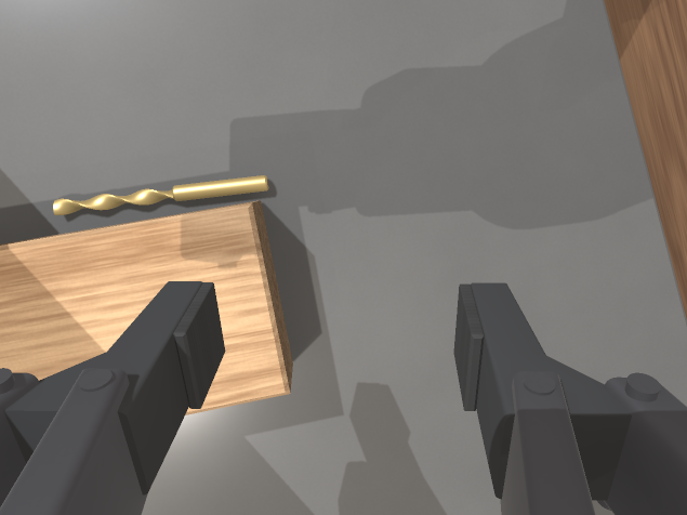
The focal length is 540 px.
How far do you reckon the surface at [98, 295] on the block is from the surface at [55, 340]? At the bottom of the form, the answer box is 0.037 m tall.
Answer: ~0.017 m
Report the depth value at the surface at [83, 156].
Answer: ~0.181 m
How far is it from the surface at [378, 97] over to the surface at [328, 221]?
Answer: ~0.045 m
